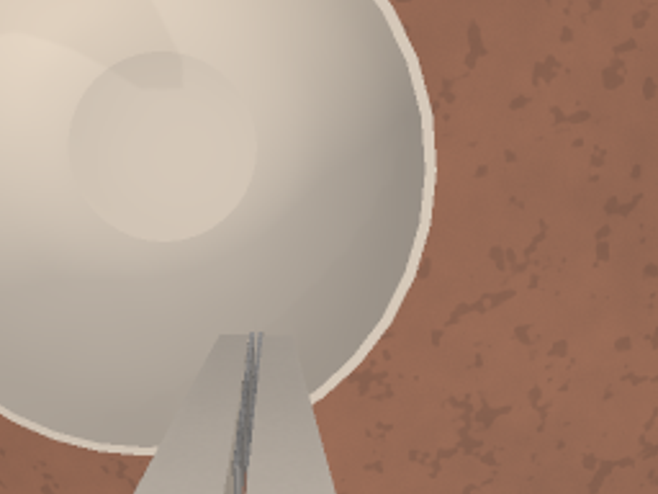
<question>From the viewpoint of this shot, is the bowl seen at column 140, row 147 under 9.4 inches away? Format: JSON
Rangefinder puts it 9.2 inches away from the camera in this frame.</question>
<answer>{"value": true}</answer>
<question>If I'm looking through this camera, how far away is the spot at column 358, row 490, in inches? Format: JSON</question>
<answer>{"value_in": 10.9}</answer>
